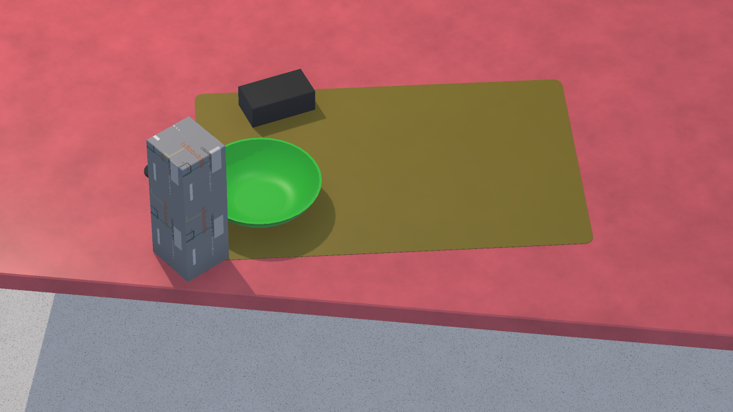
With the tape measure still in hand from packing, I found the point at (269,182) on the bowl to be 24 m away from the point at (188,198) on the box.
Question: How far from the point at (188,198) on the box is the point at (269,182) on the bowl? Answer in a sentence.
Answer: It looks closer to 24 cm, so I'd double-check that 24 m.

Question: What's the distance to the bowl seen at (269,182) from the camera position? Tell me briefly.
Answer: Around 329 cm.

